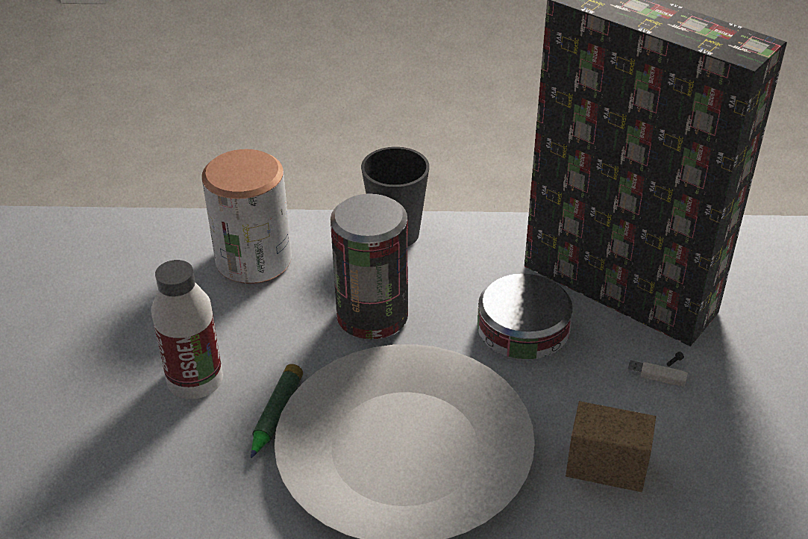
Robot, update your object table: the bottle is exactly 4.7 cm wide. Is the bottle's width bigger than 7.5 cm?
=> No
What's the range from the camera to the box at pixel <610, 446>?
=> About 84.7 cm
